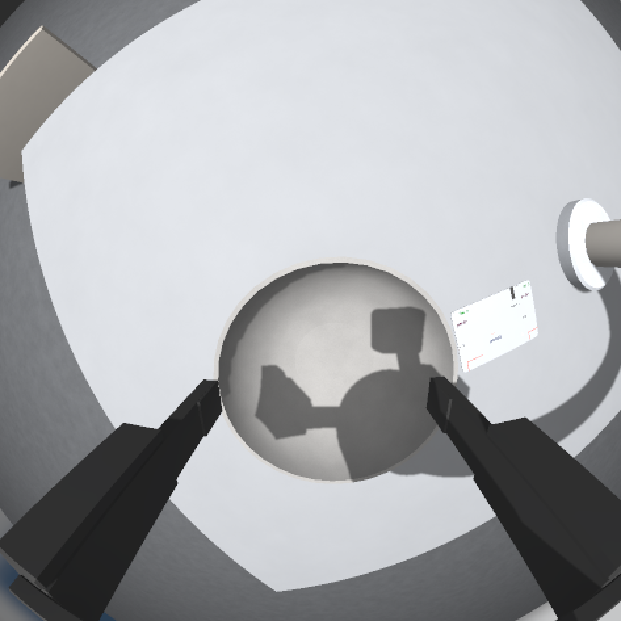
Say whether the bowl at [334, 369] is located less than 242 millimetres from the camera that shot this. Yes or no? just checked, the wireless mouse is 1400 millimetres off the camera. yes
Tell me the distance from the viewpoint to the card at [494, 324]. 203 millimetres
